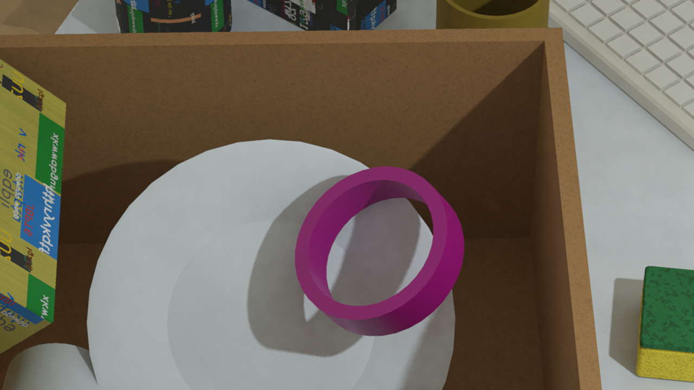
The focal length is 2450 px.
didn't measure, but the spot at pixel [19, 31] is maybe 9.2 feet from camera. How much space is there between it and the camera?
Roughly 8.4 feet.
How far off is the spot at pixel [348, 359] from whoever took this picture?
The camera is 4.6 feet from the spot at pixel [348, 359].
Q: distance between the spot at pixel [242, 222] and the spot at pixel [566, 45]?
Roughly 1.1 feet.
